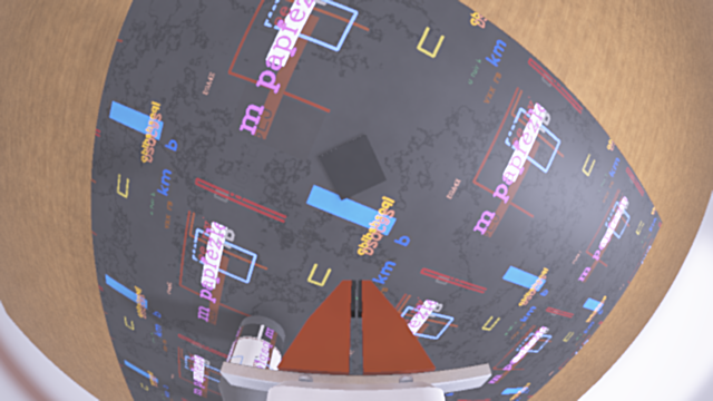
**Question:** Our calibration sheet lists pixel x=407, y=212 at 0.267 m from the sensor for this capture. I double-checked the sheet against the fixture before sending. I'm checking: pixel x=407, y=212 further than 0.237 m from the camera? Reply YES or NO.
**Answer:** YES

